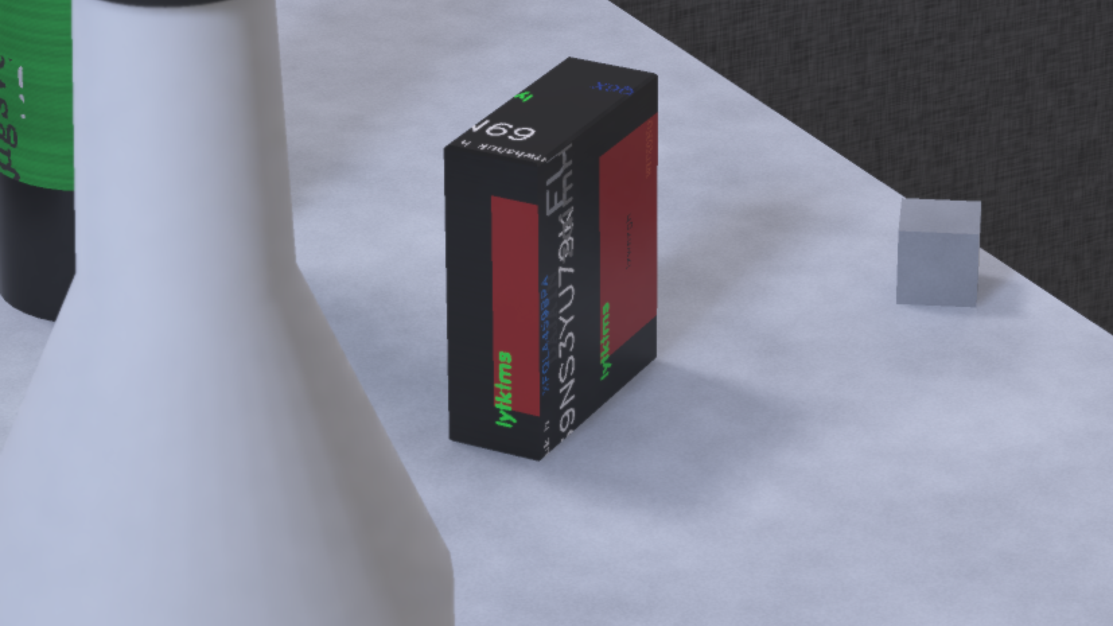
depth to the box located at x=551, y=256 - 104.1 cm
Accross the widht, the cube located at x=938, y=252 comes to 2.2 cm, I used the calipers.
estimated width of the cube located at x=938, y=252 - 2.2 cm
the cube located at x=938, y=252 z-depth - 113.1 cm
